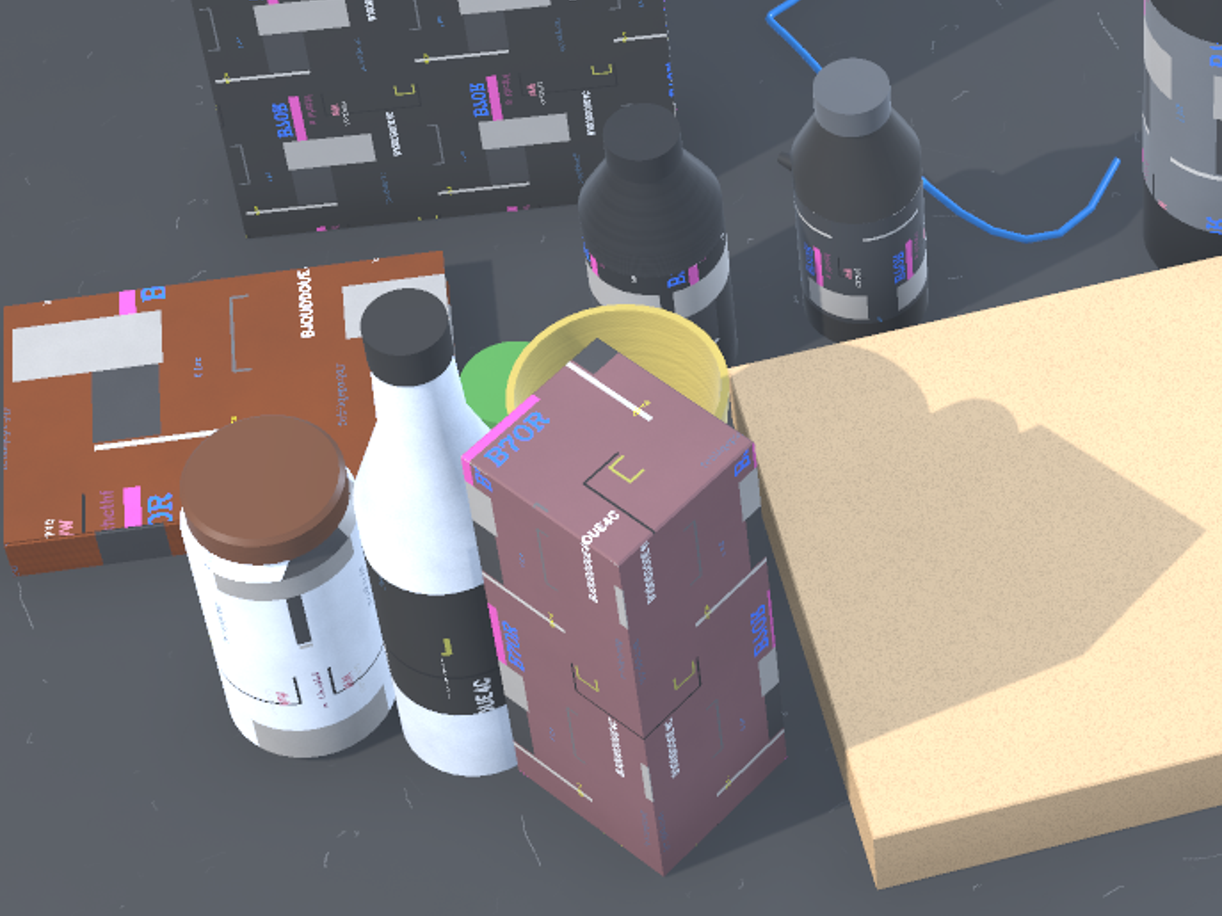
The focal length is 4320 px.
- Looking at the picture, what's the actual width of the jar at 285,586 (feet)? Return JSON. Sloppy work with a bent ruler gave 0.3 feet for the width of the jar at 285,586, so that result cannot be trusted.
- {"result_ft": 0.2}
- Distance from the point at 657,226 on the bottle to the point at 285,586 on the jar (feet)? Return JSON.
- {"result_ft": 0.7}
